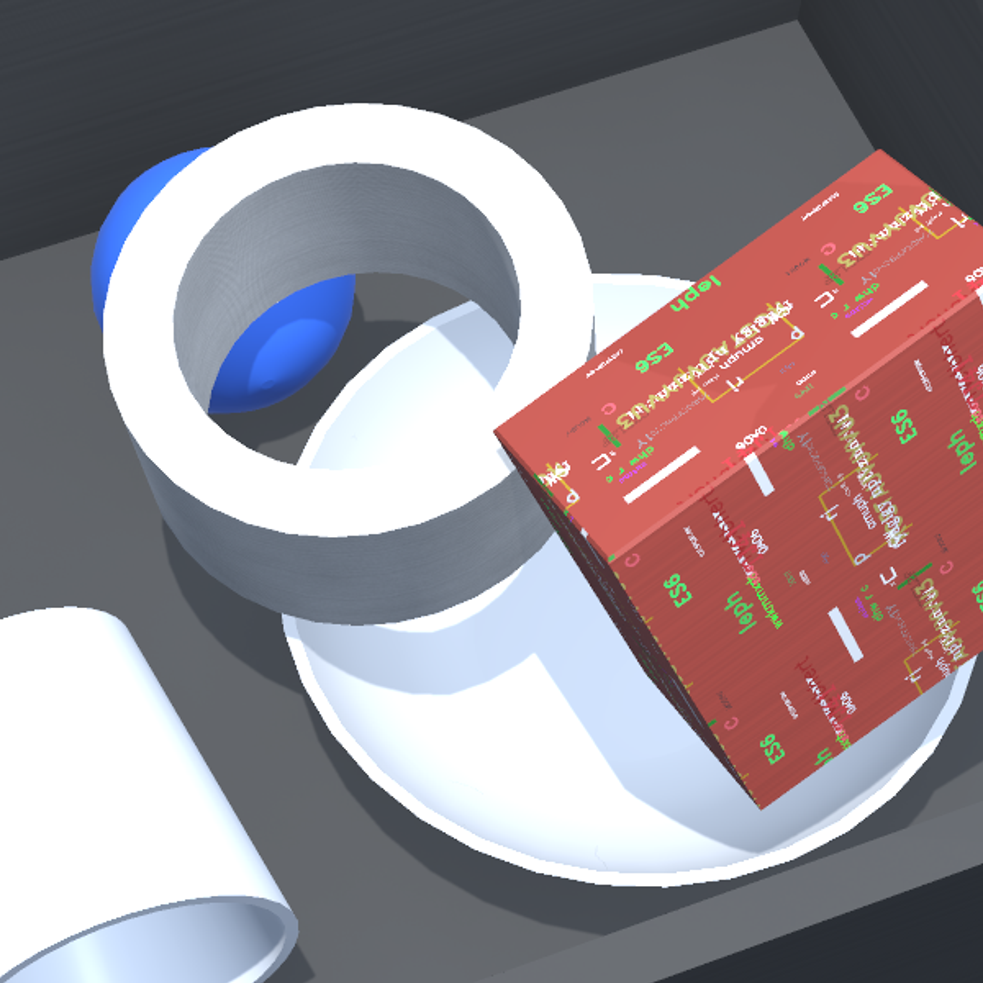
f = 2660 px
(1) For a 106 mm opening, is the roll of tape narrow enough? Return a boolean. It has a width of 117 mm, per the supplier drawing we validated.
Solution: false
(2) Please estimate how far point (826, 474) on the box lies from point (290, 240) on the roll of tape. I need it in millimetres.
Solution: ~188 mm
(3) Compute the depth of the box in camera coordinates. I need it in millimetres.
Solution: ~633 mm
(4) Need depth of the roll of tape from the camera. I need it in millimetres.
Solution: ~749 mm
